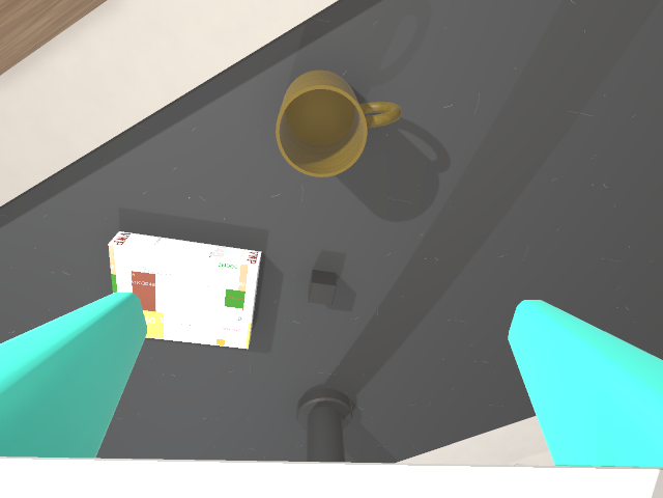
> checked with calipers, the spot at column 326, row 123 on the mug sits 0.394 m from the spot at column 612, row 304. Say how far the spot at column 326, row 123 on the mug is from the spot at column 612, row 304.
0.394 m
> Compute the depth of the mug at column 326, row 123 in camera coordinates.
0.355 m
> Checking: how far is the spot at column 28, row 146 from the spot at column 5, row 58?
0.219 m
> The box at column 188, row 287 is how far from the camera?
0.409 m
